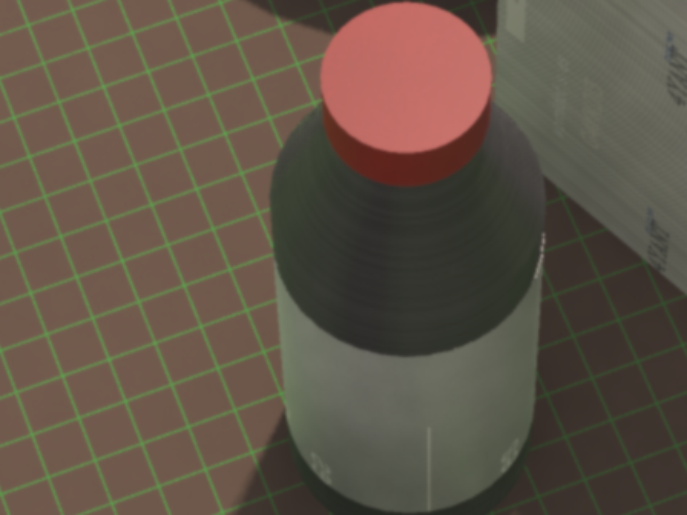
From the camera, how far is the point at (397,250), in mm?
around 708 millimetres

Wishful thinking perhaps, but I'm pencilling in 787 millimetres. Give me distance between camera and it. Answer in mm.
around 708 millimetres

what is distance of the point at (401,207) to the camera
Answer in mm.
around 701 millimetres

